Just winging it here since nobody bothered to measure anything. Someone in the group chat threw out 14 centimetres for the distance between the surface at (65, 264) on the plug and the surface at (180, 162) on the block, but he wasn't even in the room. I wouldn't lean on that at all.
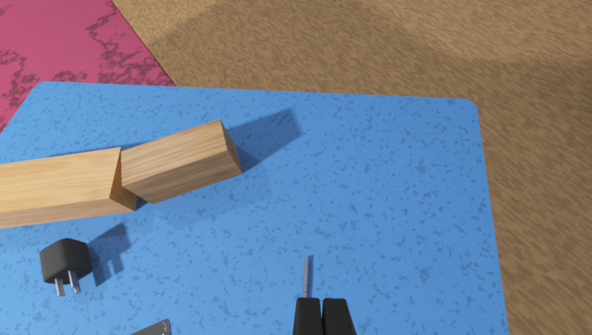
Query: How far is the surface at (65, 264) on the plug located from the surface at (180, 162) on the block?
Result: Approx. 13.5 centimetres.
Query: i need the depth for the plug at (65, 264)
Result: Approx. 25.9 centimetres.
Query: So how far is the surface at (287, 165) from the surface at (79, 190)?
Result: Approx. 20.8 centimetres.
